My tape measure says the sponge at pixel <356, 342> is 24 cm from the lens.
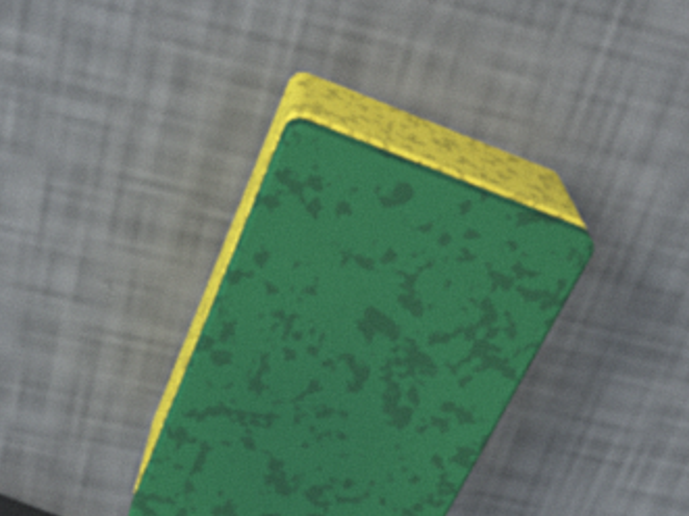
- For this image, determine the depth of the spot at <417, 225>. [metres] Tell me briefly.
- 0.228 metres.
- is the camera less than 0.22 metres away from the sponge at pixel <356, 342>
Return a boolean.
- False
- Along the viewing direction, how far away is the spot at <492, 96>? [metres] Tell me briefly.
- The camera is 0.261 metres from the spot at <492, 96>.
